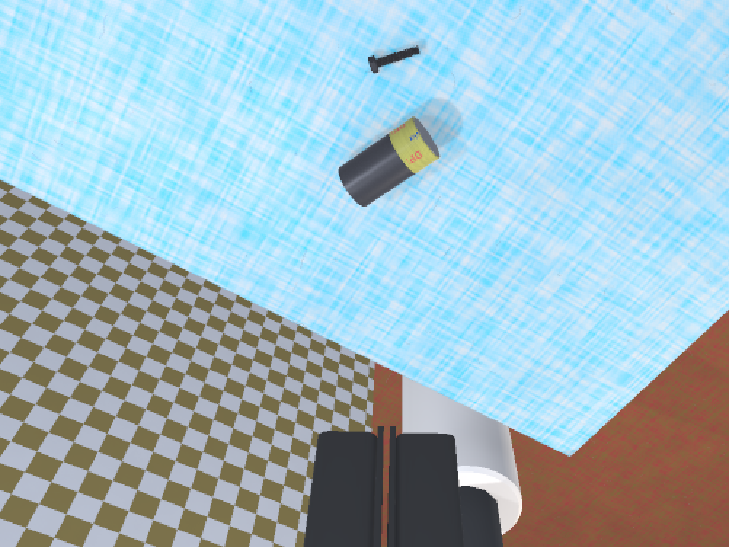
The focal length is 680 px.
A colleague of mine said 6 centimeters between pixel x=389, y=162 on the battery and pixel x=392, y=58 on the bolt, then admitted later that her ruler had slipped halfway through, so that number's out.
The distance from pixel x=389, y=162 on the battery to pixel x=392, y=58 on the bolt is 5 centimeters.
